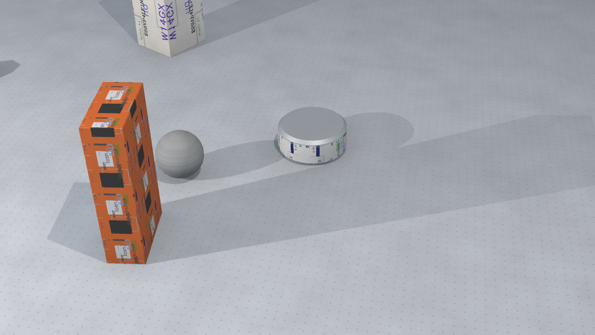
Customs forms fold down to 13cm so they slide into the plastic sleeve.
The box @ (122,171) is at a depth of 74cm.
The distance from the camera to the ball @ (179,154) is 89cm.
